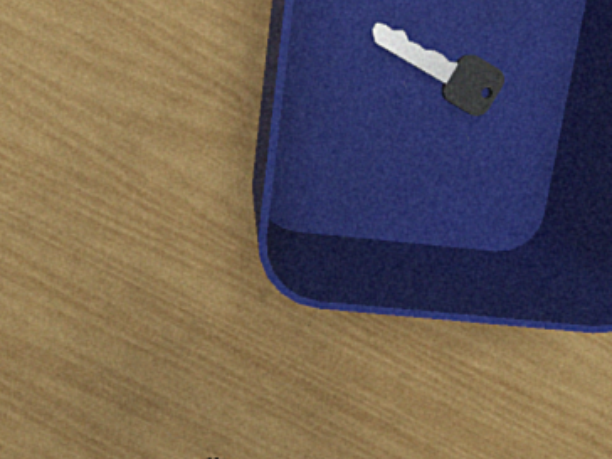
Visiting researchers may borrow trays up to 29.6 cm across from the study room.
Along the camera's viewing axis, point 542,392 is 28.5 cm out.
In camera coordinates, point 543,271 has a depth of 23.8 cm.
